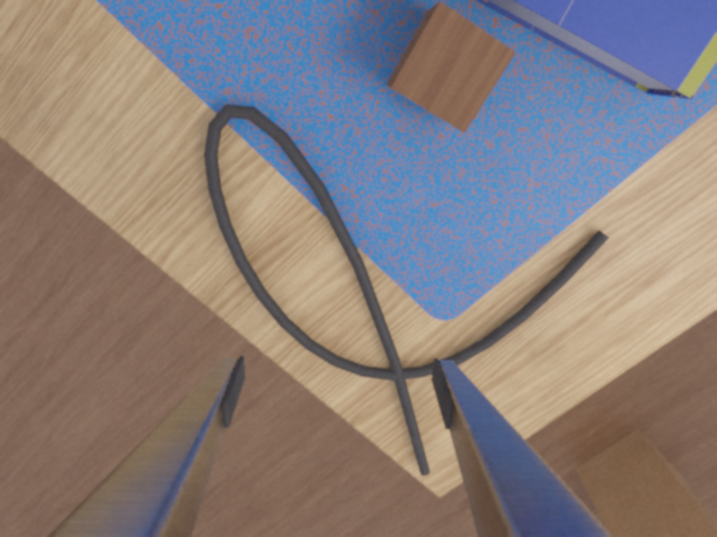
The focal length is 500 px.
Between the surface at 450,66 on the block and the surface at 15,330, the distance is 1.43 metres.
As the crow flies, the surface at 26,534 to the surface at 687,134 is 1.98 metres.
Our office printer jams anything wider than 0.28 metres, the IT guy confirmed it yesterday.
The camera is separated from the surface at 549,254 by 0.26 metres.
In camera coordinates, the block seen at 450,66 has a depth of 0.19 metres.
